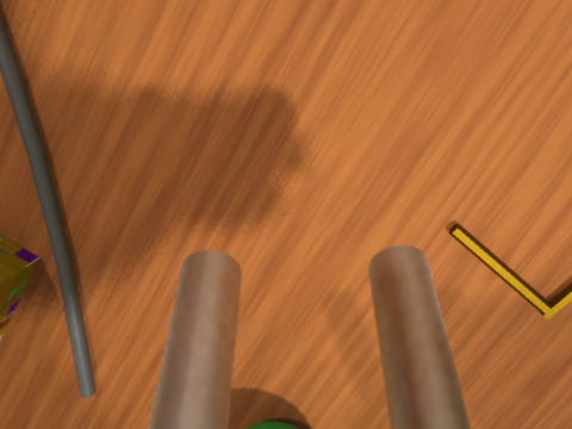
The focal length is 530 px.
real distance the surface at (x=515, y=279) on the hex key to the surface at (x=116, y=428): 192 mm.
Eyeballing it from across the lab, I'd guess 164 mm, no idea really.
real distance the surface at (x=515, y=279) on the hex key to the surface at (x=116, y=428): 192 mm.
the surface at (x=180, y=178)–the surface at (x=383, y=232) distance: 82 mm.
